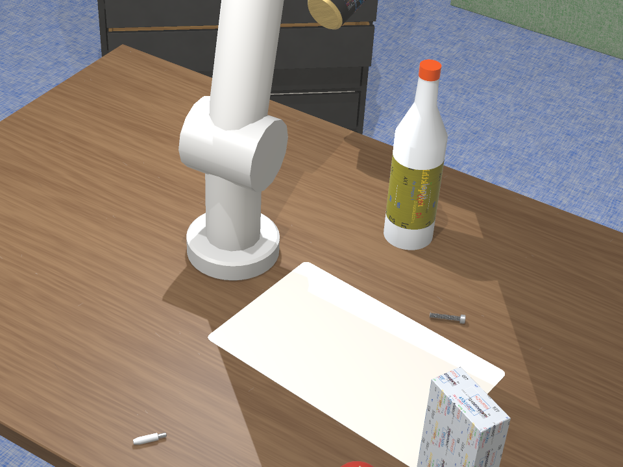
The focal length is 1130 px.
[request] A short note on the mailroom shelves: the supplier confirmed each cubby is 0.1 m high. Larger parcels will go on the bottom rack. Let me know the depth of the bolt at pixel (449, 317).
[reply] 1.59 m, roughly.
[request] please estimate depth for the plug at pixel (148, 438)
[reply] About 1.39 m.
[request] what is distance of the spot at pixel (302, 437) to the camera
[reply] That's 1.41 m.
